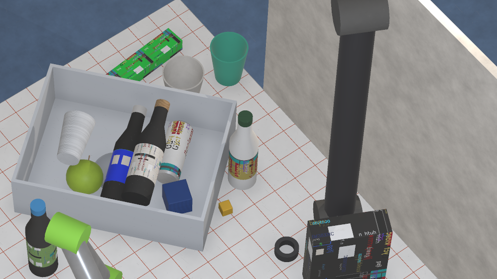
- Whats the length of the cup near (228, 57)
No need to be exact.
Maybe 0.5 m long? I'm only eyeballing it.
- That's around 0.1 m.
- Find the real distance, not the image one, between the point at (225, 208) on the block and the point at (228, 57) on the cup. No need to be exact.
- roughly 0.4 m
